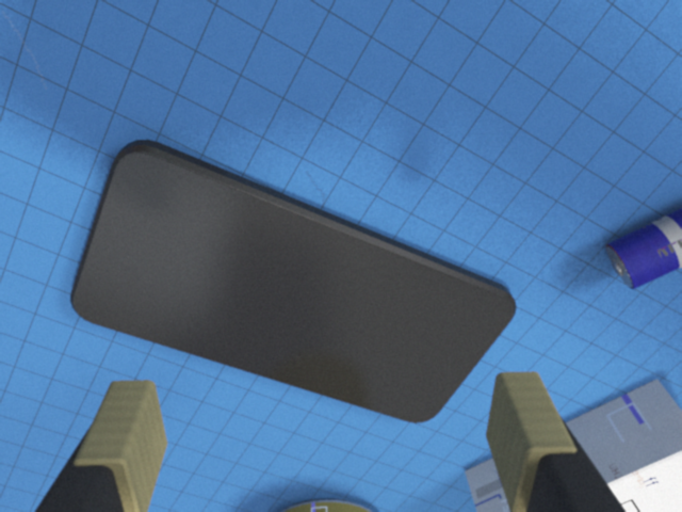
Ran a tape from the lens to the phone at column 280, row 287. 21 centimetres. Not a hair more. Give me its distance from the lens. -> 21 centimetres
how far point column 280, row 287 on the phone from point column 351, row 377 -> around 5.2 centimetres
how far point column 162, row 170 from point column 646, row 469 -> around 22 centimetres
